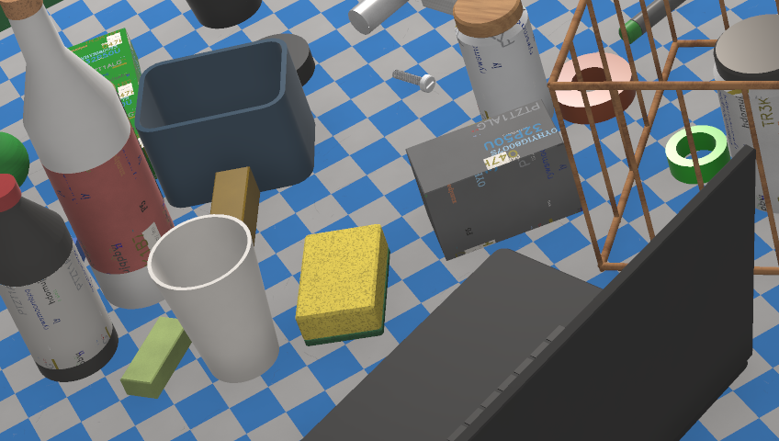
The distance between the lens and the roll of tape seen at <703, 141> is 1.87m.
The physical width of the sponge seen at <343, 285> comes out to 0.07m.
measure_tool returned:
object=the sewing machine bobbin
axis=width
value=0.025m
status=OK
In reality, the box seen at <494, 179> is 0.12m wide.
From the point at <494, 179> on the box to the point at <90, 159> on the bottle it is 0.31m.
